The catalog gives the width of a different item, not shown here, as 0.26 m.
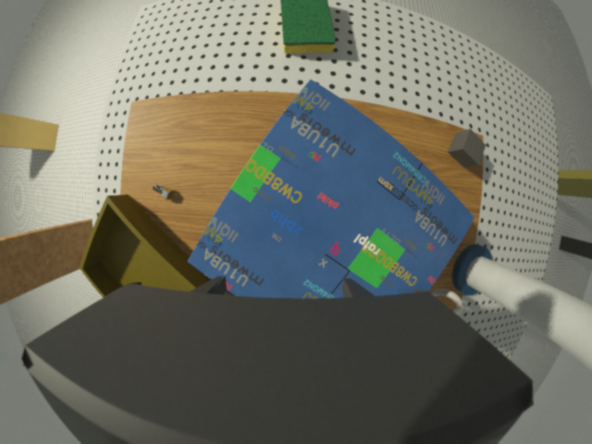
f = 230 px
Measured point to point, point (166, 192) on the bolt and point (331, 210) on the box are 0.23 m apart.
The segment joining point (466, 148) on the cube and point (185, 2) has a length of 0.55 m.
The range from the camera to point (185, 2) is 0.26 m.
